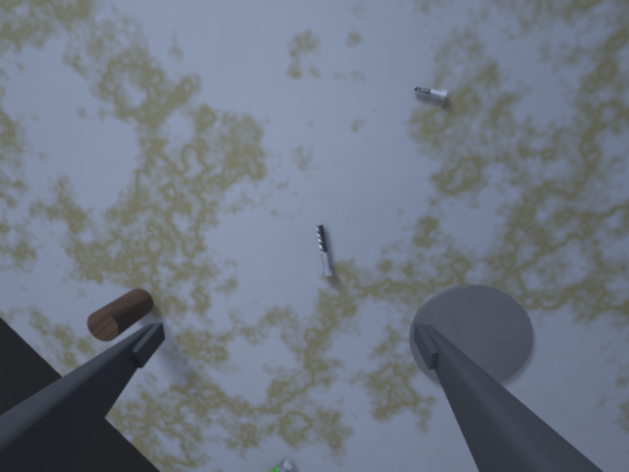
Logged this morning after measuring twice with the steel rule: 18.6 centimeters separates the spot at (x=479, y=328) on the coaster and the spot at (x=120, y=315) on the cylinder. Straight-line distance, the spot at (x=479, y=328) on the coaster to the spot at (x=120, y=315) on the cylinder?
18.6 centimeters.
